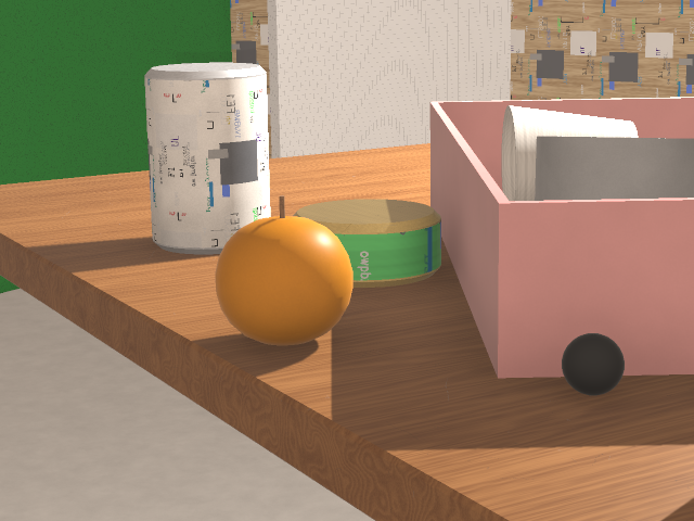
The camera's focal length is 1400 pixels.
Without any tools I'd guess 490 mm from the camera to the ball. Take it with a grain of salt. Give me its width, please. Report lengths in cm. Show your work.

Distance from the camera ~ 55.8 cm
Edges: (570, 342), (614, 386)
Size in pixels = sqrt((614 - 570)**2 + (386 - 342)**2) = 62 px
Physical size = distance from the camera * size in pixels / focal length = 55.8 * 62 / 1400 = 2.5 cm
